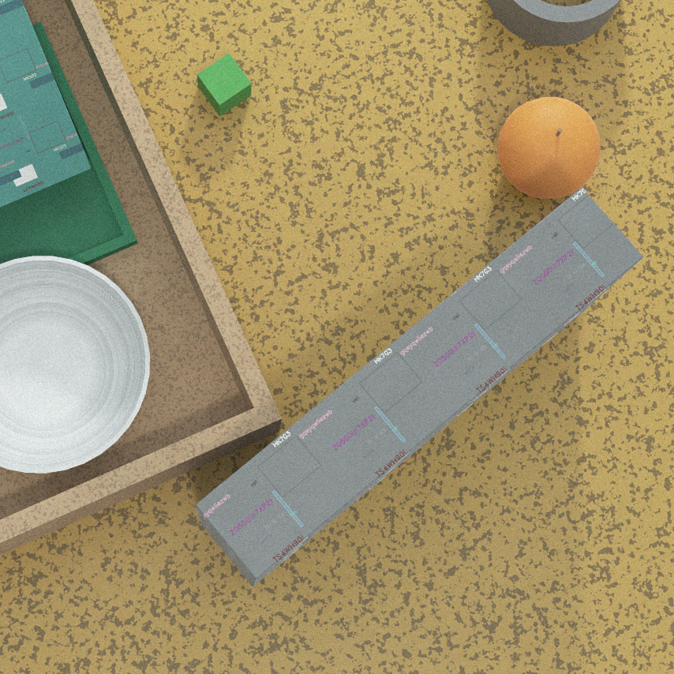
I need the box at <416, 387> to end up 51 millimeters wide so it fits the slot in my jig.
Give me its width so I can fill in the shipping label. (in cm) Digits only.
5.6
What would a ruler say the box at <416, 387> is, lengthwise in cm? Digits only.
29.6
